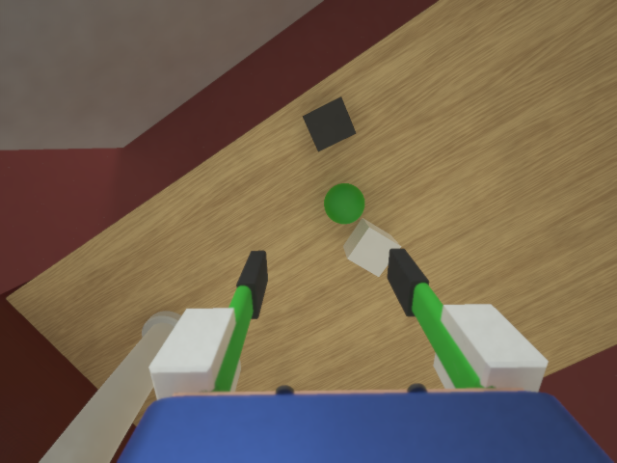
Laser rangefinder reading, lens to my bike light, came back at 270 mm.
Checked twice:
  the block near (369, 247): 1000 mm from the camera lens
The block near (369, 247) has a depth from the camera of 1000 mm.
